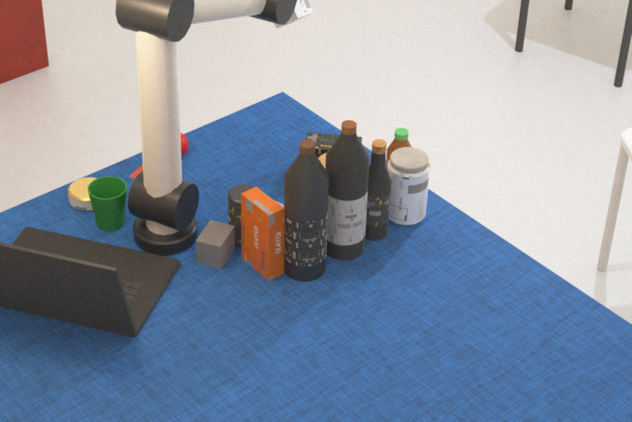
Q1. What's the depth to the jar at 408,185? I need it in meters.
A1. 2.85 m

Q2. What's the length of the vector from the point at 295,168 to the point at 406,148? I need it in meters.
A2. 0.35 m

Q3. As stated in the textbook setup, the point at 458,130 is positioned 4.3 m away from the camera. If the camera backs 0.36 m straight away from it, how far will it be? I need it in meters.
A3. 4.66 m

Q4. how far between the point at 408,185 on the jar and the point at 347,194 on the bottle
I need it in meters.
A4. 0.19 m

